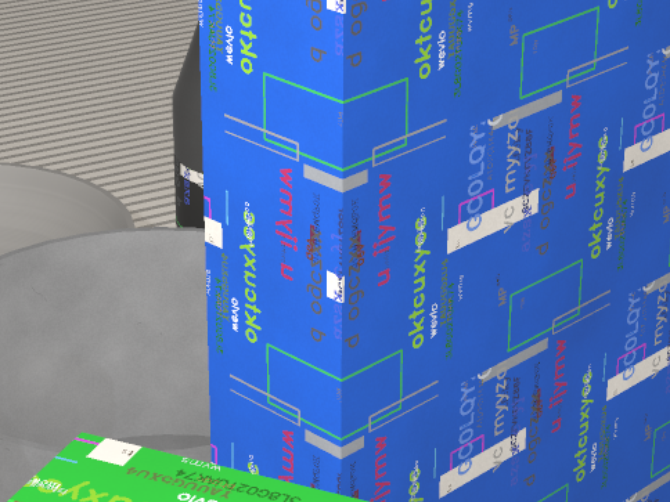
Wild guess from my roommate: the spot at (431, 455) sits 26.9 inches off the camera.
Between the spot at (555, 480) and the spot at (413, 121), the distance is 6.3 inches.
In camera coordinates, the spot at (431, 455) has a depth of 23 inches.
